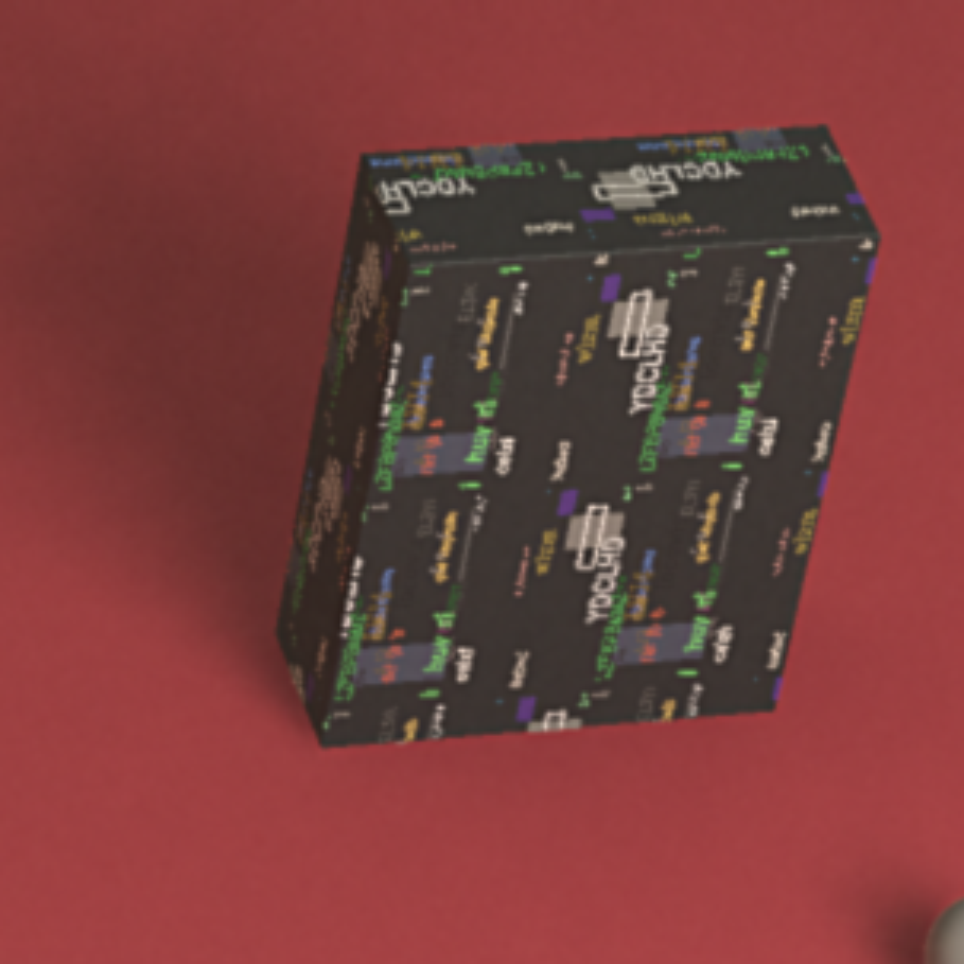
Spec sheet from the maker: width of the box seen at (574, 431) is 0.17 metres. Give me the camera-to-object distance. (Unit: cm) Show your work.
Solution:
True size ≈ 17.0 cm (given)
Edge pixels: (318, 390), (825, 480)
Size in pixels = sqrt((825 - 318)^2 + (480 - 390)^2) = 515 px
Focal length ≈ 9850 px
Distance = focal length * true size / size in pixels = 9850 * 17.0 / 515 = 325.1 cm
